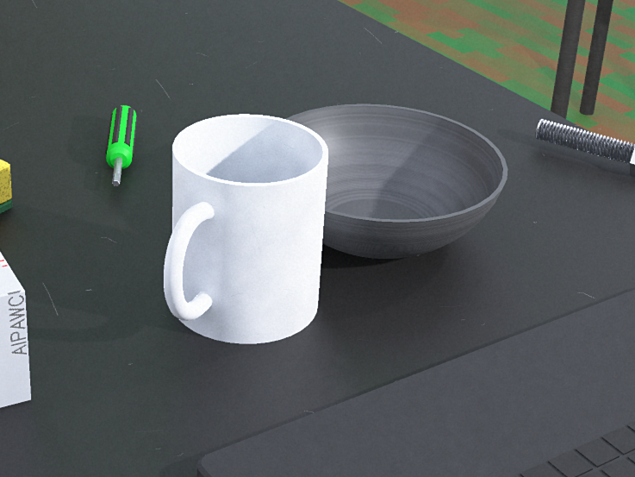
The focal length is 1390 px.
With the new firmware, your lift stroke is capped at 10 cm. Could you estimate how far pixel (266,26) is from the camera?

approximately 121.2 cm

